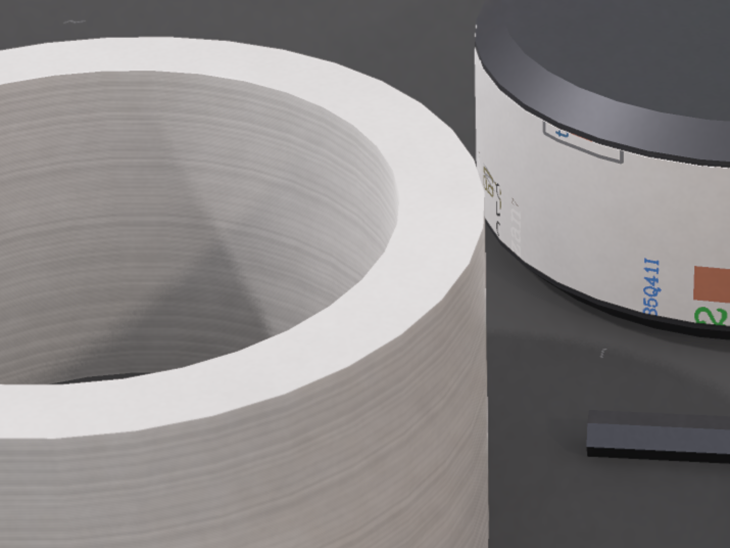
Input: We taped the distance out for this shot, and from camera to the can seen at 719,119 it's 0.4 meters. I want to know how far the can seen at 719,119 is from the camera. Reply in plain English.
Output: The camera sees the can seen at 719,119 at a depth of 0.4 meters.
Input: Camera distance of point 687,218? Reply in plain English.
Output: Point 687,218 has a depth from the camera of 0.4 meters.
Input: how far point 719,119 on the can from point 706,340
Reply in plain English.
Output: The distance from point 719,119 on the can to point 706,340 is 0.04 meters.
